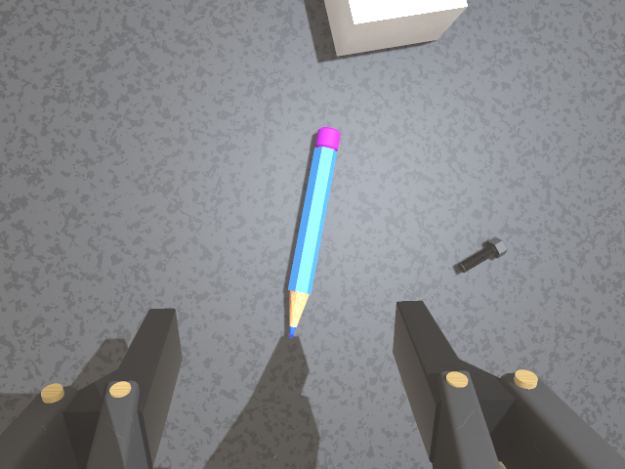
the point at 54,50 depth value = 0.21 m
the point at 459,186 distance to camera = 0.239 m
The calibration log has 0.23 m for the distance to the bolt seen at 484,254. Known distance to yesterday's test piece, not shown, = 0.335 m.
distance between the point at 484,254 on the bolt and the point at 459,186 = 0.033 m
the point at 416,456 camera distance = 0.222 m
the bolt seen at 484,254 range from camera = 0.23 m
